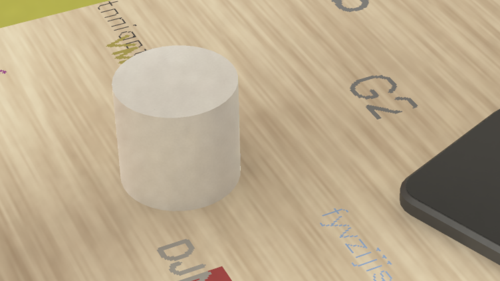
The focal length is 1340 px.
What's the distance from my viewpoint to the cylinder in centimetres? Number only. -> 45.6
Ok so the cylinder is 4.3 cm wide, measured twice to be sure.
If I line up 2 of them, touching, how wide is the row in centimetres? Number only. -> 8.6
